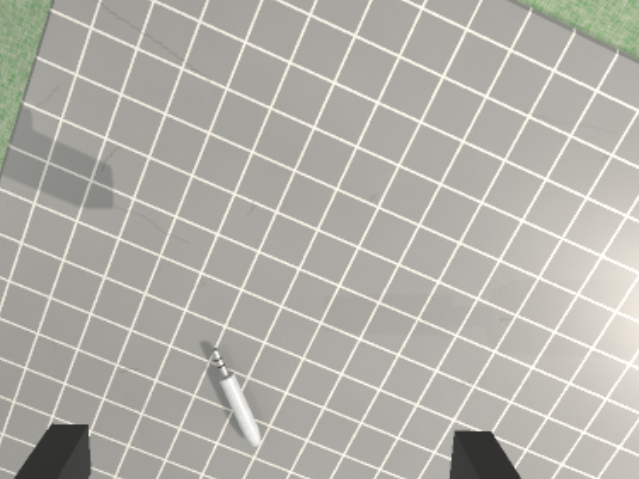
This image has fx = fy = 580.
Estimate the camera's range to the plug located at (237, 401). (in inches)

10.2 inches

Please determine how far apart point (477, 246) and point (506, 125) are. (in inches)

2 inches

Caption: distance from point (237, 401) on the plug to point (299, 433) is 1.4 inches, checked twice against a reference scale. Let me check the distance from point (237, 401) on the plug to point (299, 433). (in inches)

1.4 inches

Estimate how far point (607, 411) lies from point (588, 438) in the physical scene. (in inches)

0.6 inches

